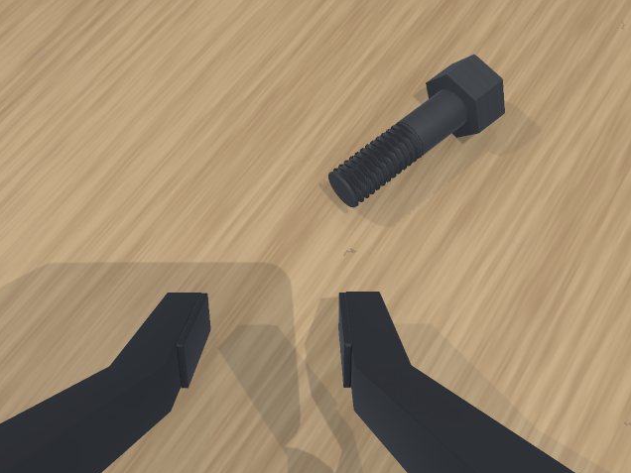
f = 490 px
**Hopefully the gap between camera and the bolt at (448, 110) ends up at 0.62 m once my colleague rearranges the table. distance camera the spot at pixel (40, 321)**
0.13 m

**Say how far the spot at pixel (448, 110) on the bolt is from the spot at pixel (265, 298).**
0.071 m

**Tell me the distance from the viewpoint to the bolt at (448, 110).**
0.133 m

